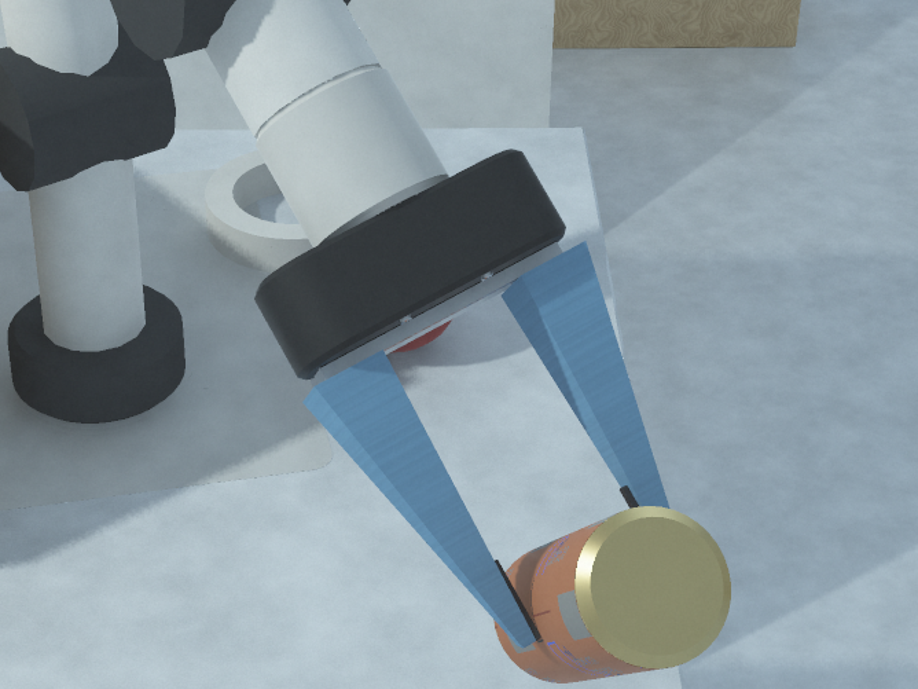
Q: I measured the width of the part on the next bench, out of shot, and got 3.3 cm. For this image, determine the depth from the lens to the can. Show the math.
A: Actual span ≈ 5.2 cm
Edge pixels: (599, 521), (623, 675)
Span in pixels = √((623 - 599)² + (675 - 521)²) = 156 px
Focal length ≈ 2070 px
Distance = focal length · actual span / span in pixels = 2070 · 5.2 / 156 = 69.0 cm
